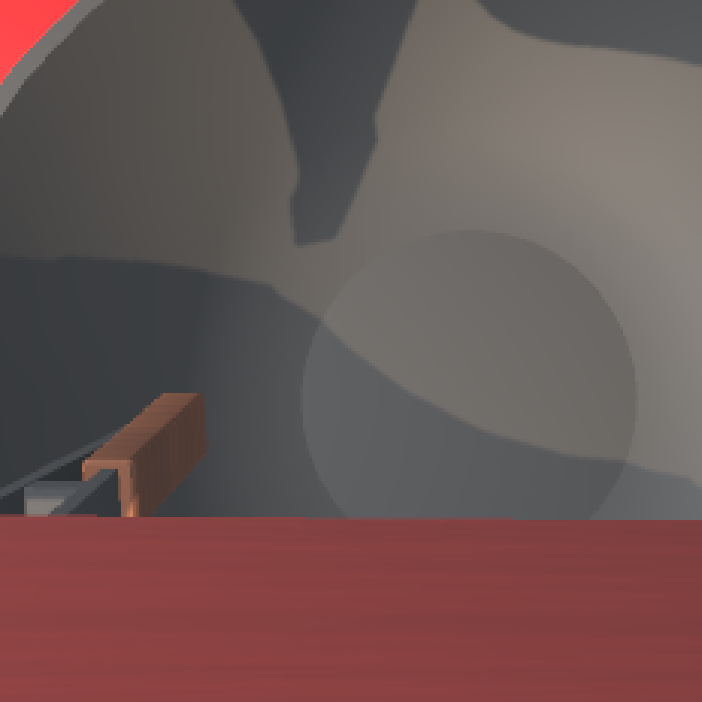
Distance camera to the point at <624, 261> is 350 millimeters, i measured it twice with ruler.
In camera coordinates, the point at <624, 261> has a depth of 350 millimeters.
